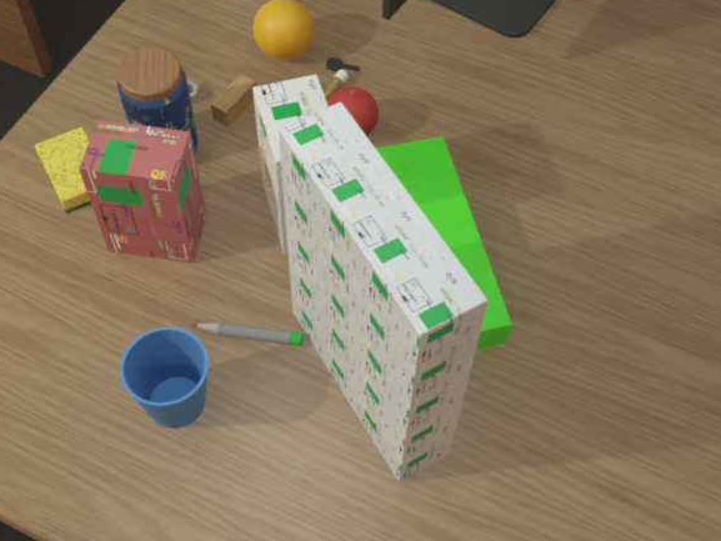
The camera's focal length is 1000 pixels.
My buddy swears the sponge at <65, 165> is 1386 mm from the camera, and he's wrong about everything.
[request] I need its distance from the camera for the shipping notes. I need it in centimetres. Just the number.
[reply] 110.9
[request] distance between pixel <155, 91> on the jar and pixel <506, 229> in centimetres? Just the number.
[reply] 40.6
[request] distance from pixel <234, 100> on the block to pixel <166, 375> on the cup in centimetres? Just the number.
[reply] 34.8
